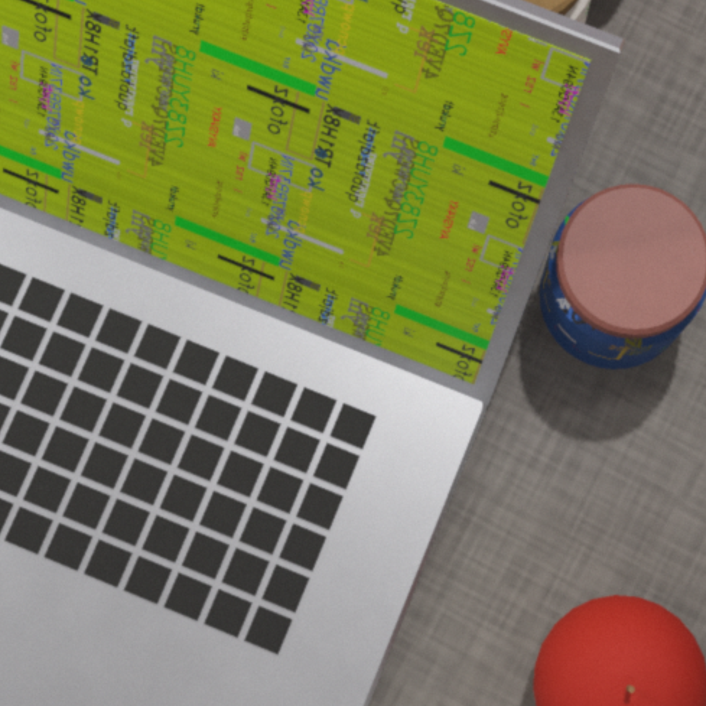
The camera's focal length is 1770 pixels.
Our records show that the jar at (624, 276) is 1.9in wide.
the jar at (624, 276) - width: 1.9in.
